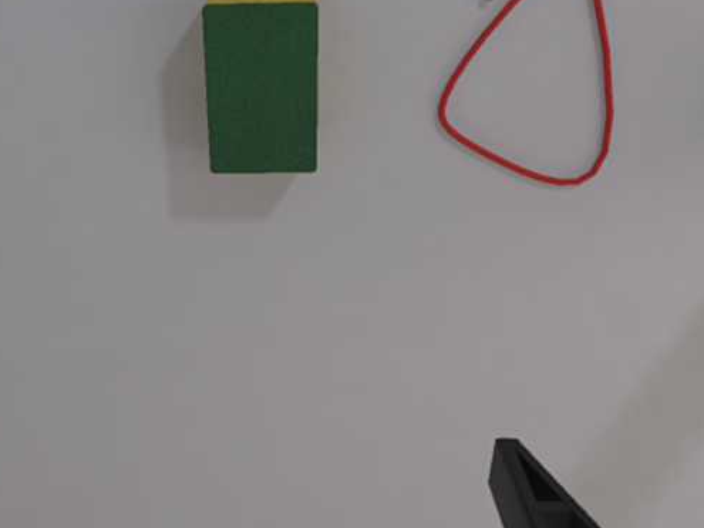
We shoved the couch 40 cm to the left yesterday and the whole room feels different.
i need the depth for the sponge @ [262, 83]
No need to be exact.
Around 40 cm.
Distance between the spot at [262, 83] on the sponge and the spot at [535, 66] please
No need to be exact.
Around 15 cm.
